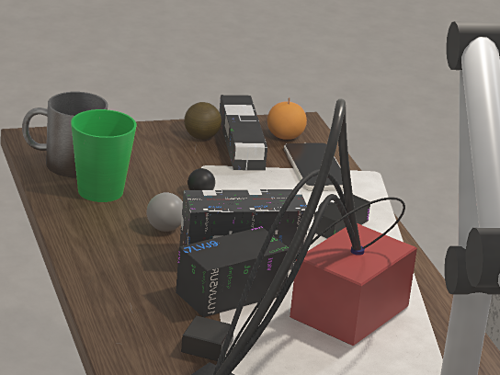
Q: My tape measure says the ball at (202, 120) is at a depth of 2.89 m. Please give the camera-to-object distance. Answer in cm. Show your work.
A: Distance ≈ 289.0 cm (given)
There's nothing to calculate: the depth is 289.0 cm.
